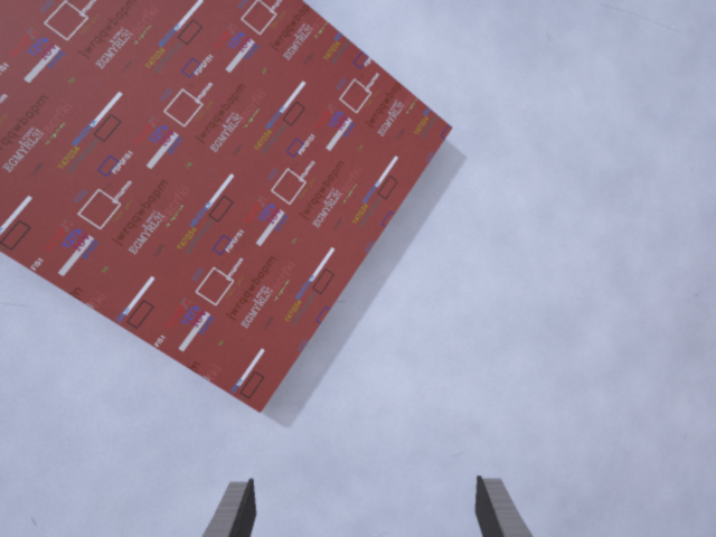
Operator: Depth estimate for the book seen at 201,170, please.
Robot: Approximately 190 mm.
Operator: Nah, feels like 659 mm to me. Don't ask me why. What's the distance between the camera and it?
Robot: Approximately 190 mm.
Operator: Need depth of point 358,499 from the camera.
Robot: Approximately 214 mm.
